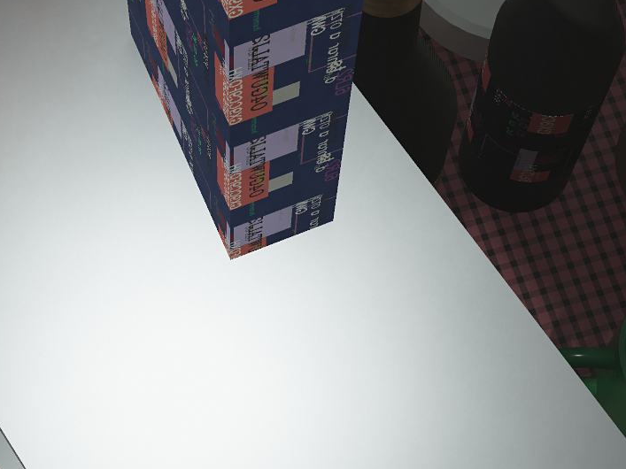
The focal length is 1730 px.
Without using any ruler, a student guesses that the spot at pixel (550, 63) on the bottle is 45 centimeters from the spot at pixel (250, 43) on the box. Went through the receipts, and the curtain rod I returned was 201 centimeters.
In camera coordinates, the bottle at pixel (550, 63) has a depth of 77 centimeters.
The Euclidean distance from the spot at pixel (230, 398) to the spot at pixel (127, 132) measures 10 centimeters.
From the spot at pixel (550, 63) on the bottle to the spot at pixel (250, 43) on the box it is 37 centimeters.
